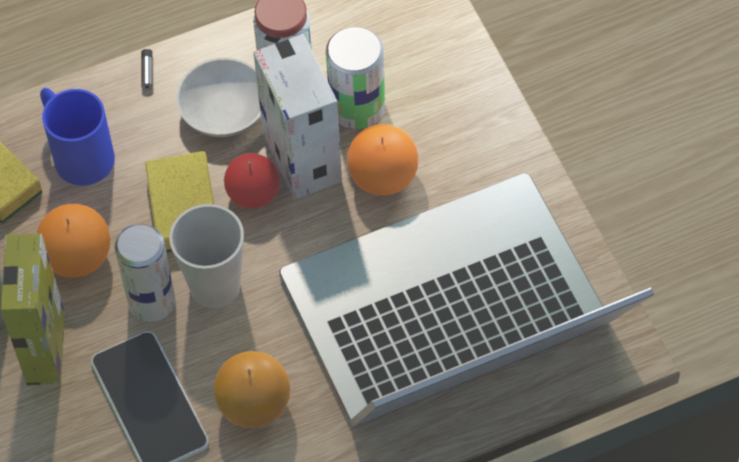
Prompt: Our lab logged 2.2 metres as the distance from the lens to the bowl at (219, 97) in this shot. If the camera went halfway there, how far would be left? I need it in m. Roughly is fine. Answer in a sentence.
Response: That comes to 1.1 metres.

